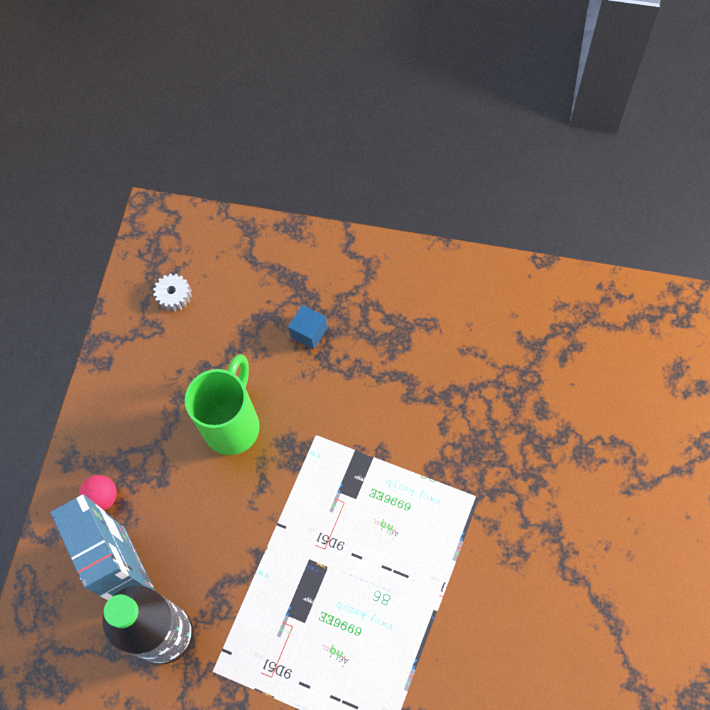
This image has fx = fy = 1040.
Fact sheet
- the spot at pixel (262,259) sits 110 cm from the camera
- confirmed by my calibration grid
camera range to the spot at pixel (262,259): 110 cm
